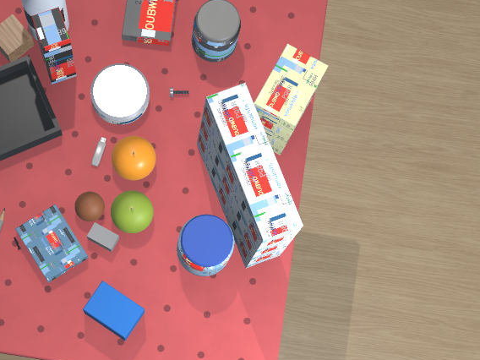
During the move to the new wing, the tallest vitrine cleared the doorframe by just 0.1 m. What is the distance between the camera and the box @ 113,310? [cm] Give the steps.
Real span ≈ 4.8 cm
Opposite edges: (103, 325), (123, 296)
Span in the image = √((123 − 103)² + (325 − 296)²) = 35 px
Focal length ≈ 1300 px
Distance from the camera = focal length × real span / span in the image = 1300 × 4.8 / 35 = 178.3 cm
